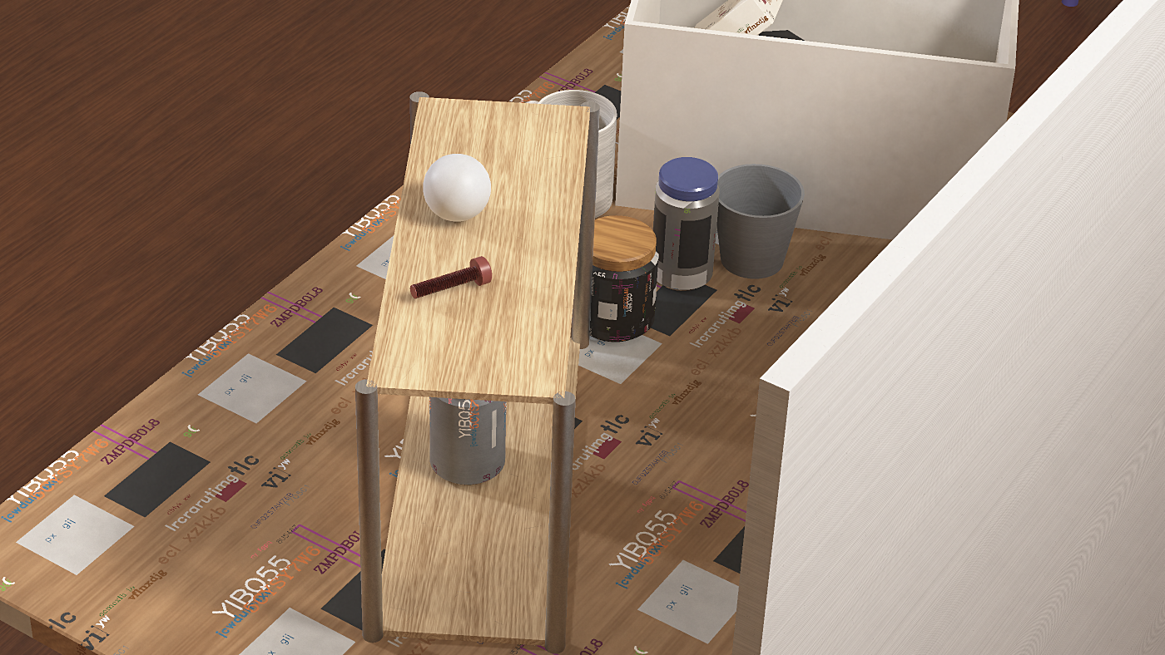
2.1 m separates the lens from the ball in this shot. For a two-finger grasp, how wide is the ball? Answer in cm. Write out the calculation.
Distance from the camera = 210.0 cm (as stated)
Edges: (423, 187), (490, 187)
Size in pixels = 490 − 423 = 67 px
Focal length ≈ 2530 px
True size = distance from the camera × size in pixels ÷ focal length = 210.0 × 67 ÷ 2530 = 5.6 cm
